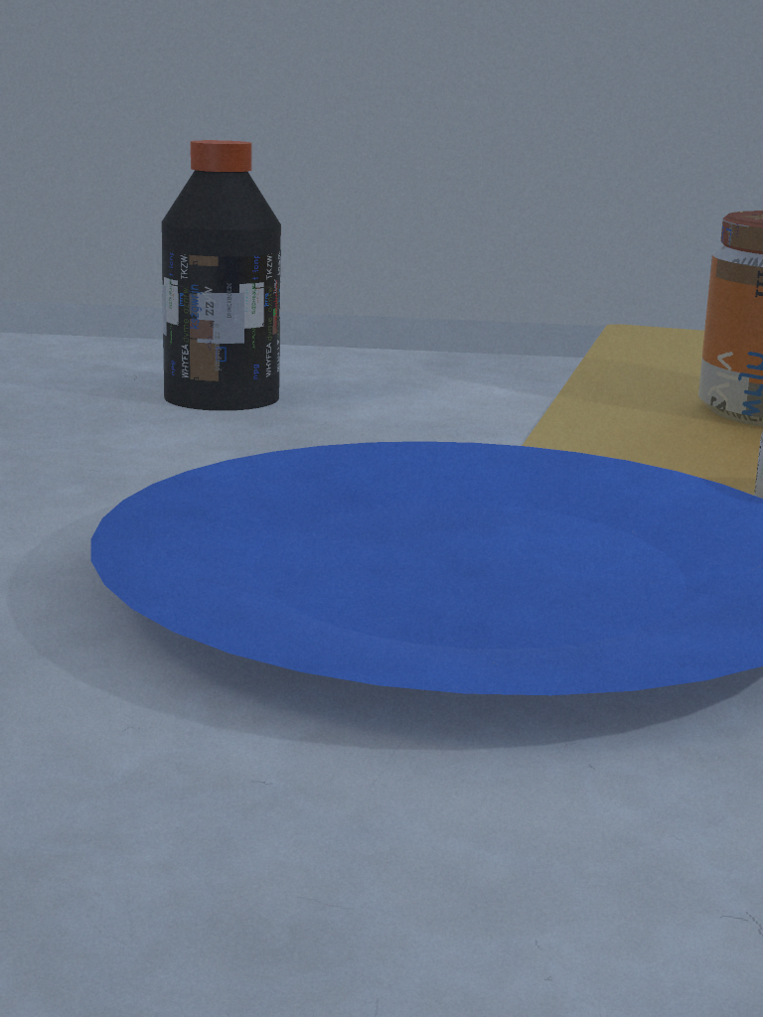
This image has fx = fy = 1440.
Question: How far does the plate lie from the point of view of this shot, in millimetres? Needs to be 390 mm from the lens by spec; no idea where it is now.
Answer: 492 mm.

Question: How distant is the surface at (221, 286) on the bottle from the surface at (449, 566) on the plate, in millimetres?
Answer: 262 mm.

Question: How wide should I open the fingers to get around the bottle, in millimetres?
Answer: 58 mm.

